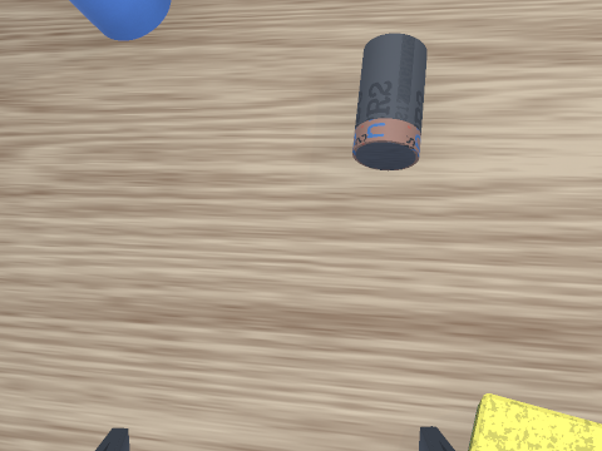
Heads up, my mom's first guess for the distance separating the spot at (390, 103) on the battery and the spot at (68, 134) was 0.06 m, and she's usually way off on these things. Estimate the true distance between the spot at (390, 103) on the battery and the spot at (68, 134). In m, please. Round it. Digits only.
0.2
